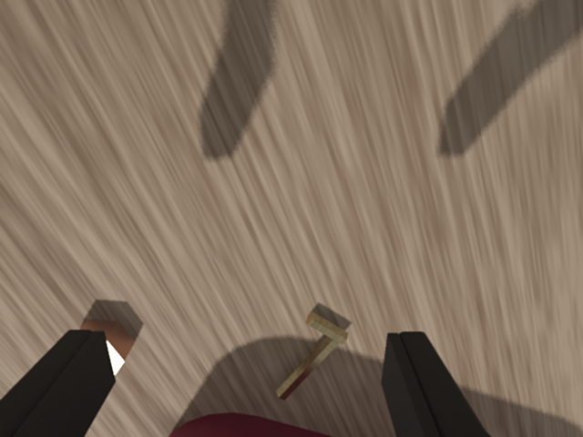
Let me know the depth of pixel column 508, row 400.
15.5 centimeters
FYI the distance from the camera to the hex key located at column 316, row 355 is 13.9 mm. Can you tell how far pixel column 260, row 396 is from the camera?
15.2 centimeters
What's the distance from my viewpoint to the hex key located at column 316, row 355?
Roughly 13.9 centimeters. The 13.9 mm figure must have the wrong number or unit.
